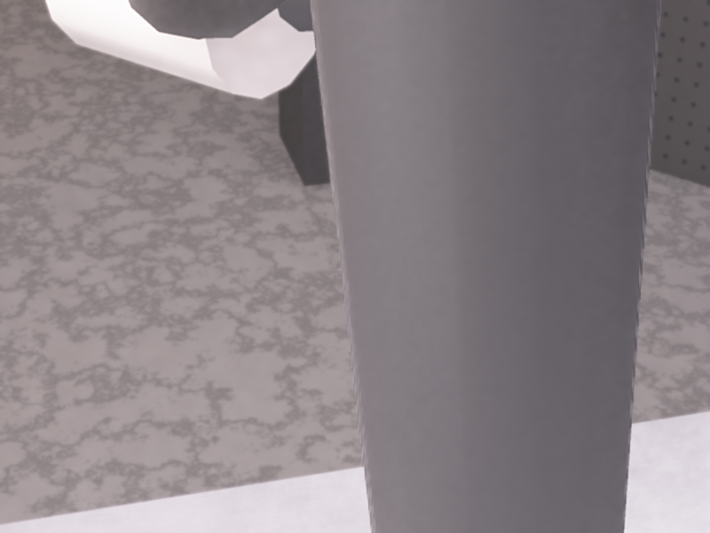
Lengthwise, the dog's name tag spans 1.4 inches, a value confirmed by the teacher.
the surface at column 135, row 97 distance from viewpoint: 126.4 inches
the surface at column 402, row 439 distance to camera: 9.2 inches
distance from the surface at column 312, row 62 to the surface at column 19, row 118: 33.4 inches
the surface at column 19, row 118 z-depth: 121.7 inches
